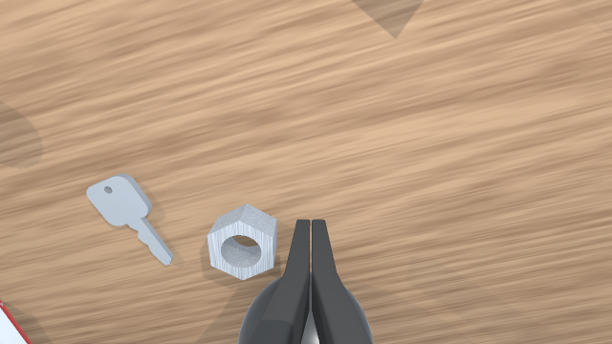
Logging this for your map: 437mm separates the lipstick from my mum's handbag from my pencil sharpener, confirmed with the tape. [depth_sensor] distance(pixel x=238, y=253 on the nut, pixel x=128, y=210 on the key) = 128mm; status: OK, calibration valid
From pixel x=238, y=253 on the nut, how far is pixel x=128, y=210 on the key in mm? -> 128mm
